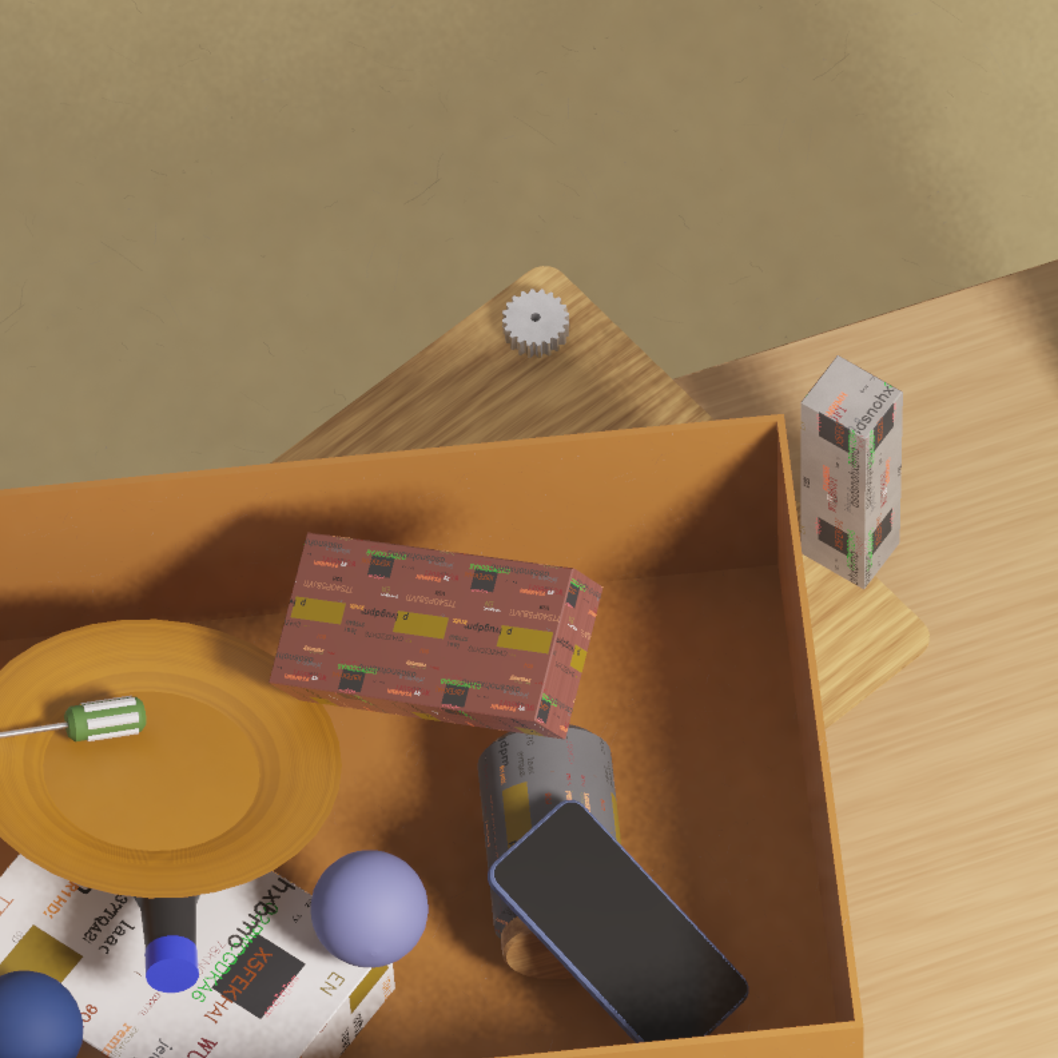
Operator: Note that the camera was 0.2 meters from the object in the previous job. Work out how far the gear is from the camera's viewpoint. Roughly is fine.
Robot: 4.5 meters
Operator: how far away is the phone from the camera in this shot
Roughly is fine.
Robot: 4.3 meters
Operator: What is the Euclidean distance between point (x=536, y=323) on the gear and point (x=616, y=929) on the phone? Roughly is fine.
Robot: 0.5 meters
